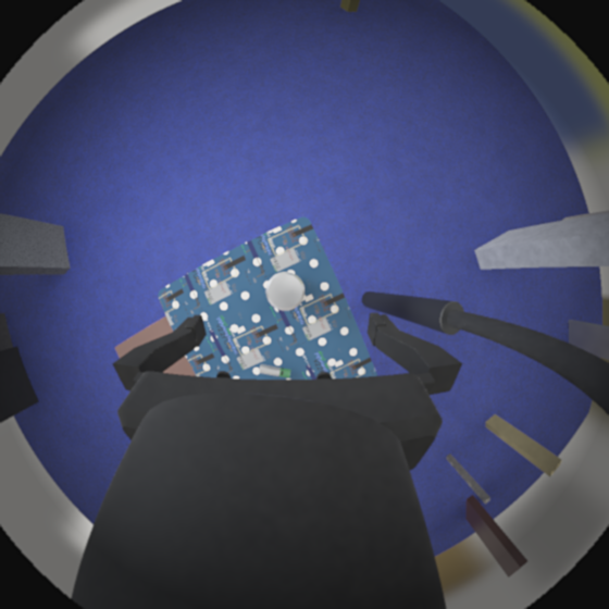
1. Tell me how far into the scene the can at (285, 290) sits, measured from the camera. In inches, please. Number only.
15.4
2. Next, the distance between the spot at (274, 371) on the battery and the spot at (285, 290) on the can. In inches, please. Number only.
8.3
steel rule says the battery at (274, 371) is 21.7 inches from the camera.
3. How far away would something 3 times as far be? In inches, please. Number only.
65.1
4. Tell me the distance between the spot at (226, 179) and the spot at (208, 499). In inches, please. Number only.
59.2
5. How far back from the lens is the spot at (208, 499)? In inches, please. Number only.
0.8
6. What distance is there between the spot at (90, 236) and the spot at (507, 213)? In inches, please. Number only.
131.2
